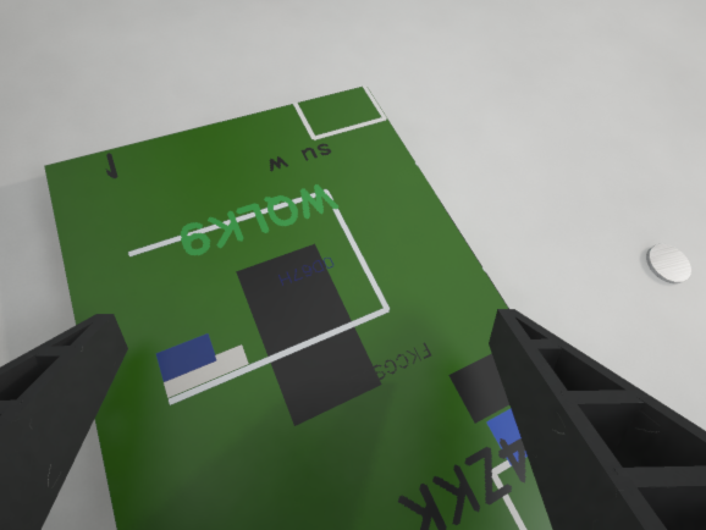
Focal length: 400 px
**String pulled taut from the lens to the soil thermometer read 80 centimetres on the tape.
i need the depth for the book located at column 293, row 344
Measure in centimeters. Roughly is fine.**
Approx. 13 centimetres.

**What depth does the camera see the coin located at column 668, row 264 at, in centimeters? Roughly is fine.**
Approx. 17 centimetres.

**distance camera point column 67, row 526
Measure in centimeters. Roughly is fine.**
Approx. 11 centimetres.

